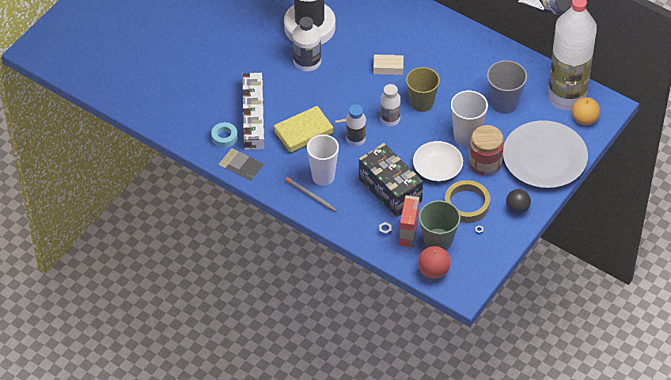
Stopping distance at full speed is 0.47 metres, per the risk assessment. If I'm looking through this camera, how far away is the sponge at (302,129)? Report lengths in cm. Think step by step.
True size ~ 11.7 cm
Opposite edges: (280, 140), (327, 119)
Size in the image = sqrt((327 - 280)**2 + (140 - 119)**2) = 51 px
Focal length ~ 2010 px
Depth = focal length * true size / size in the image = 2010 * 11.7 / 51 = 461.1 cm
